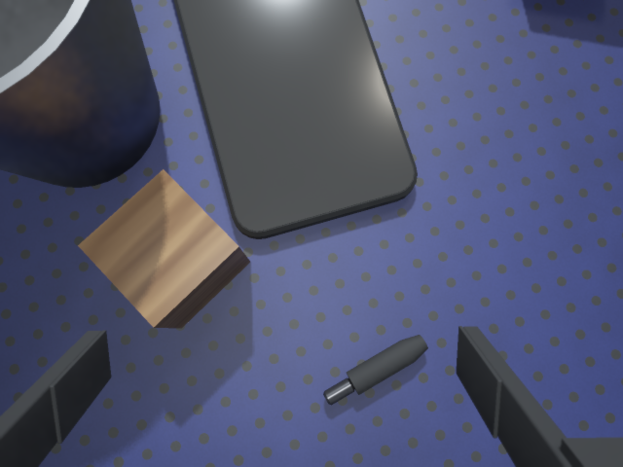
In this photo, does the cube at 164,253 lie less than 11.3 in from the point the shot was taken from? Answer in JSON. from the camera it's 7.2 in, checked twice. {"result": true}
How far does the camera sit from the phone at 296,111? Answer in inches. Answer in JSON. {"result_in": 9}
